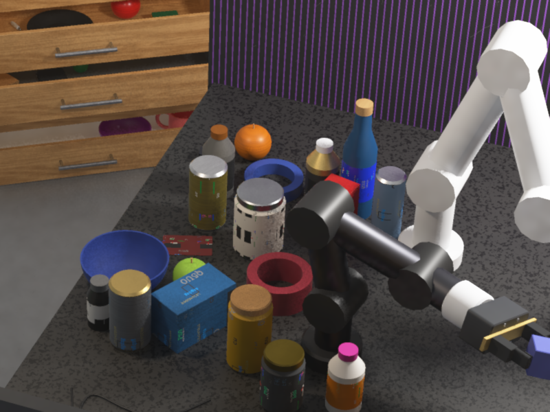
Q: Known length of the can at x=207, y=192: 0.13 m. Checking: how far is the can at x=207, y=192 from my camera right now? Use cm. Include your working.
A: Actual size = 13.0 cm (as stated)
Edges: (207, 230), (208, 155)
Apparent size = √((208 − 207)² + (230 − 155)²) = 75 px
Focal length ≈ 1670 px
Distance = focal length × actual size / apparent size = 1670 × 13.0 / 75 = 289.5 cm
